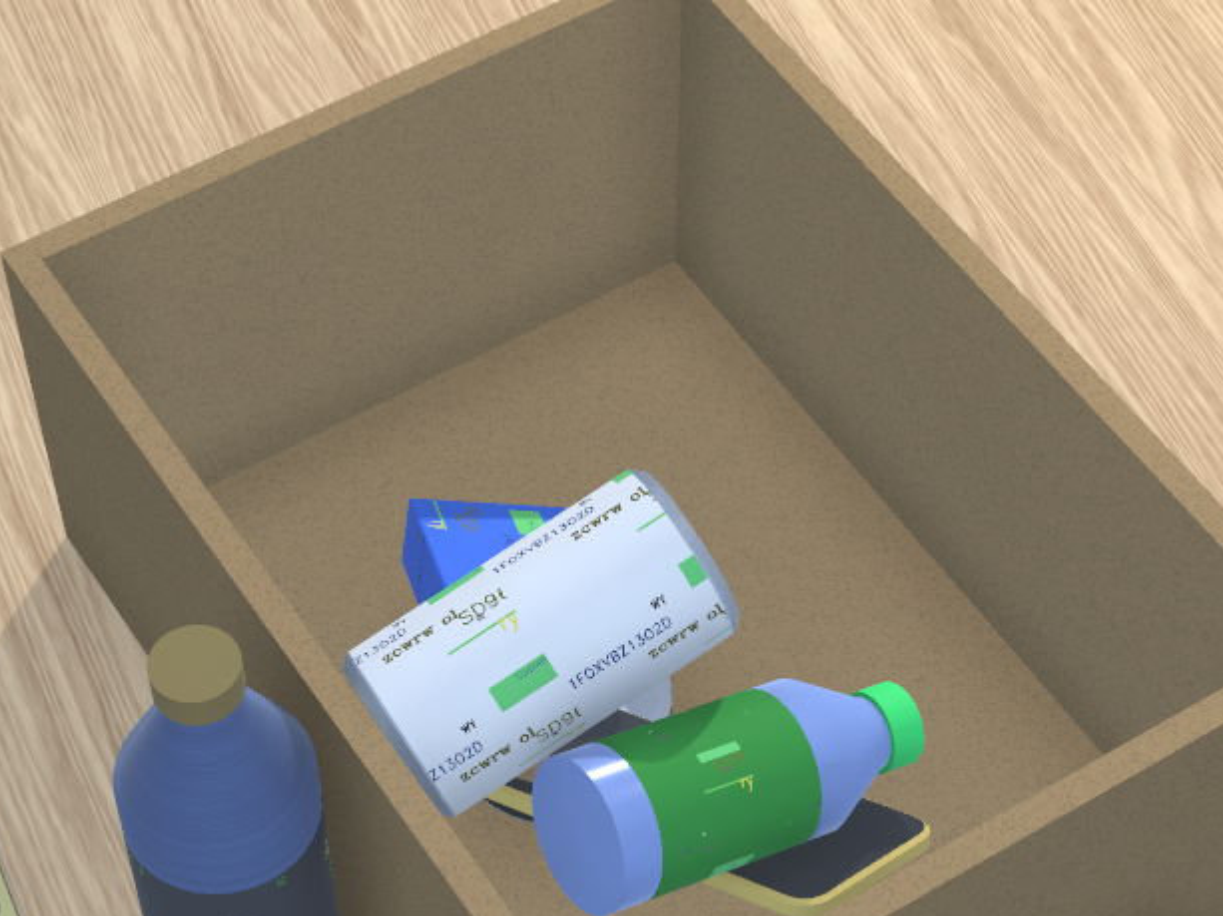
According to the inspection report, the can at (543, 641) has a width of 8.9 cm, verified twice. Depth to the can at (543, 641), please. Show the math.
Actual size ≈ 8.9 cm (given)
Endpoints: (491, 560), (597, 721)
Size in the image = sqrt((597 - 491)^2 + (721 - 560)^2) = 193 px
Focal length ≈ 3180 px
Distance = focal length * actual size / size in the image = 3180 * 8.9 / 193 = 146.6 cm
